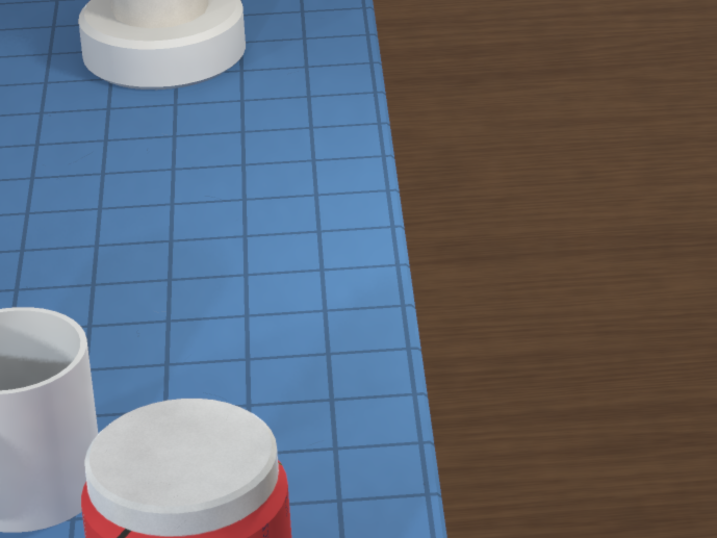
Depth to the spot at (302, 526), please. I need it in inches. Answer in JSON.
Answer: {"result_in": 43.5}
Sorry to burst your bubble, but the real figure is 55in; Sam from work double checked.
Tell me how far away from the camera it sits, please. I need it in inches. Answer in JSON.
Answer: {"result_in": 55}
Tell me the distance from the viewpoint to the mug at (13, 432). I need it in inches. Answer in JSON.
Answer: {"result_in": 53.8}
